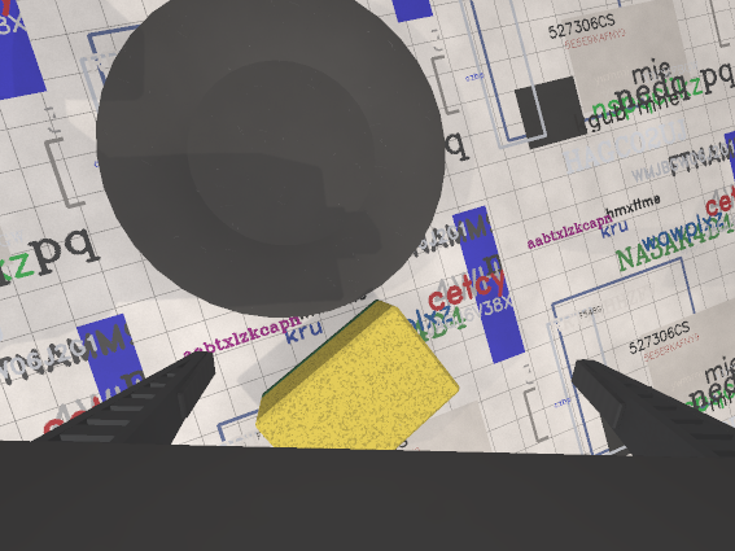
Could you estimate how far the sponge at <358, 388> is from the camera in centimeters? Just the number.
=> 17.9
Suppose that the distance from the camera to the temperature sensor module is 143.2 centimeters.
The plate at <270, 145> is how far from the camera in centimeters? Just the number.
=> 20.2
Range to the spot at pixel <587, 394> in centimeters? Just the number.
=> 9.5
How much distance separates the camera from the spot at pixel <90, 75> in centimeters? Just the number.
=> 18.5
